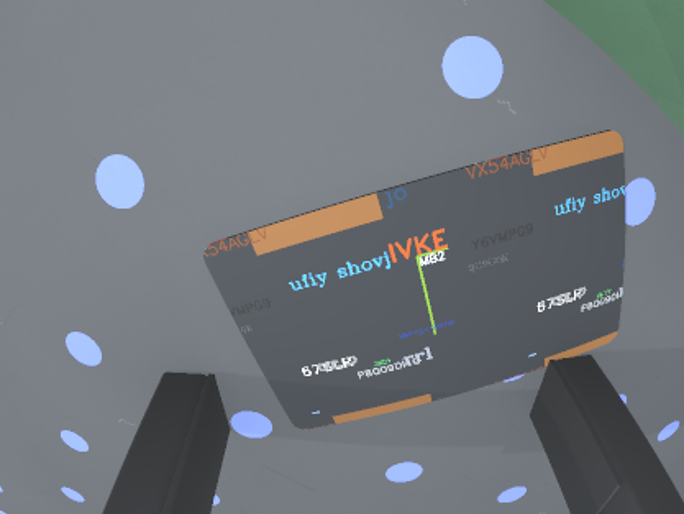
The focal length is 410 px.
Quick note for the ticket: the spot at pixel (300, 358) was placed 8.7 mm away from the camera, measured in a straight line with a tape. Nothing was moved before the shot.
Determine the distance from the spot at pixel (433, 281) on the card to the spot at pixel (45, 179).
Roughly 8.2 cm
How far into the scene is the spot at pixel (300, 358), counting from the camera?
Roughly 8.7 cm. The 8.7 mm figure must have the wrong number or unit.
